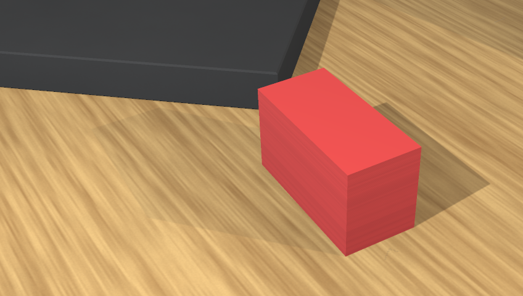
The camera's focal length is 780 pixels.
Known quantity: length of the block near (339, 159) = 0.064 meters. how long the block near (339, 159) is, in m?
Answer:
0.064 meters
